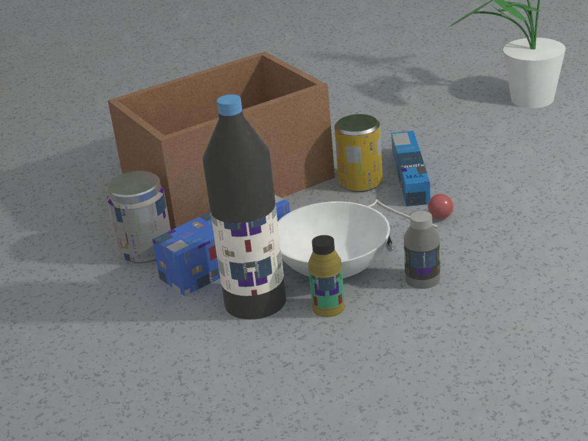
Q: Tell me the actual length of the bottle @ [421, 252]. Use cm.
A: 11
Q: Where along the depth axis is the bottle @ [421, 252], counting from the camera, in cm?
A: 145
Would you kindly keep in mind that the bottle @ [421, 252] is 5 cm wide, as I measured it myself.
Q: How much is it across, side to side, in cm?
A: 5
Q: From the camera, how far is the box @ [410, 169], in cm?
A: 176
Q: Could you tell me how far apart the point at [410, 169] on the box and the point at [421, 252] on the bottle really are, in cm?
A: 29
